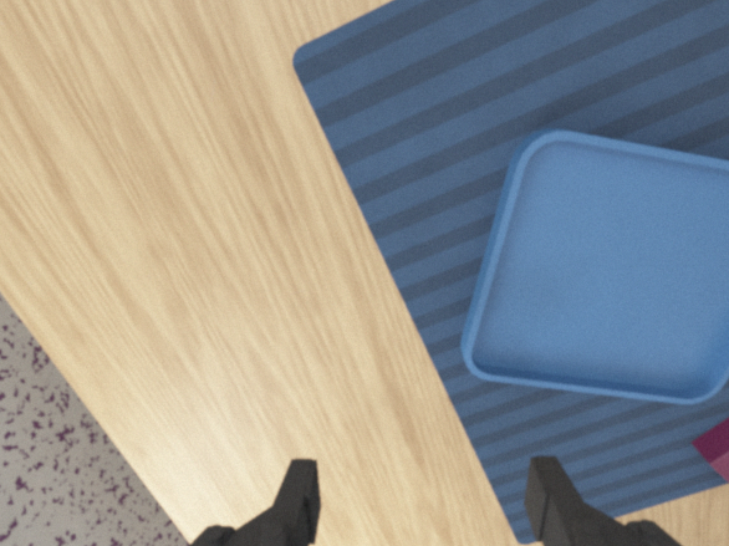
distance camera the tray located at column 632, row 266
I'd estimate 25.4 centimeters.
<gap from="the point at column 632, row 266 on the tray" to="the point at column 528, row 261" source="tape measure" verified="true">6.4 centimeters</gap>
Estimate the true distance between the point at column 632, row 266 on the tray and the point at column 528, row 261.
Straight line: 6.4 centimeters.
